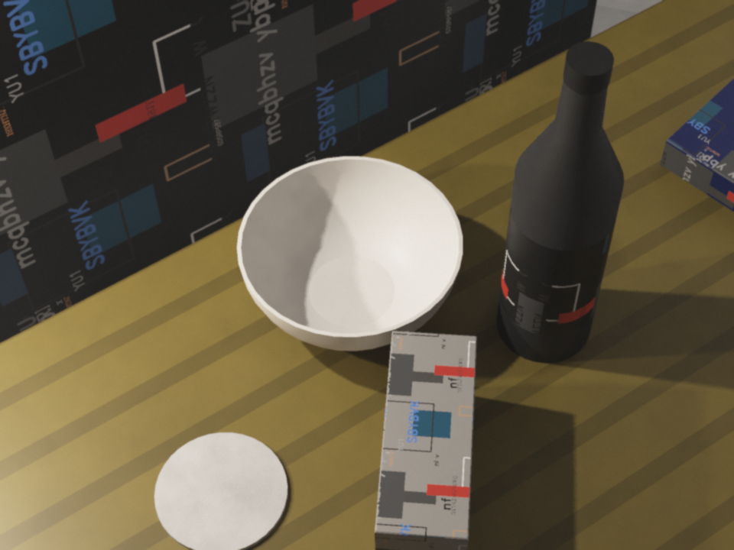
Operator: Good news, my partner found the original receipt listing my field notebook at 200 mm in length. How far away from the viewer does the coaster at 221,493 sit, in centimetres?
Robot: Estimated at 98.7 centimetres.
